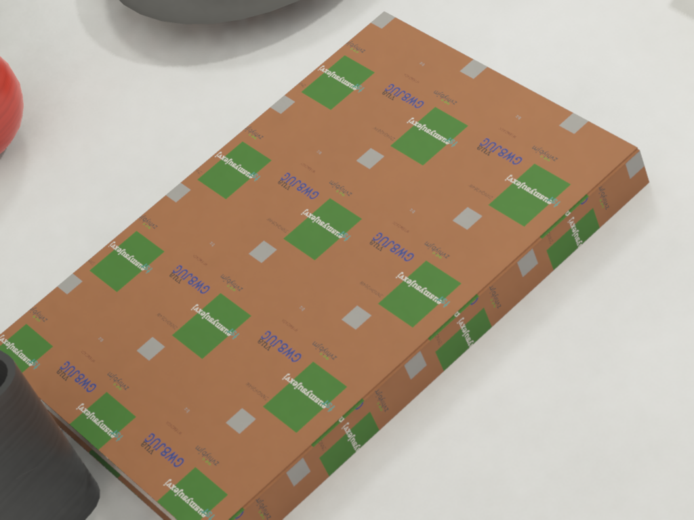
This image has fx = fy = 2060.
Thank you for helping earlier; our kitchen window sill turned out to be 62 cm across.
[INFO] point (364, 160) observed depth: 87.1 cm
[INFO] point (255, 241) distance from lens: 85.9 cm
